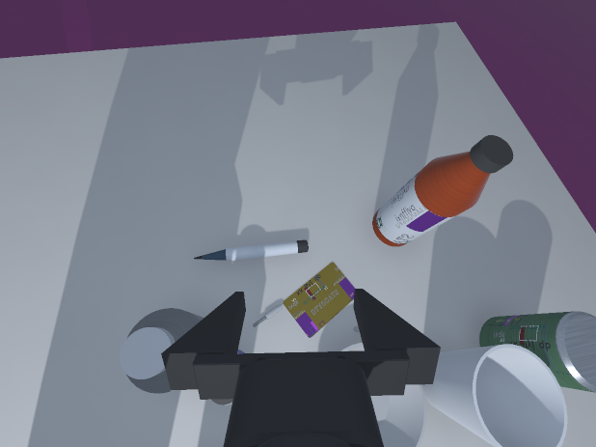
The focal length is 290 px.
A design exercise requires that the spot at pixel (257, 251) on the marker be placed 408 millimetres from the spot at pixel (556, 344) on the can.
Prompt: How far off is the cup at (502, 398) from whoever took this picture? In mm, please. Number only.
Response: 311

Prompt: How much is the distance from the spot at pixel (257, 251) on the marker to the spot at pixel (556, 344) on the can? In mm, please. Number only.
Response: 321

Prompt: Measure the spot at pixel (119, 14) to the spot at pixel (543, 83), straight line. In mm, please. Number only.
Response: 2329

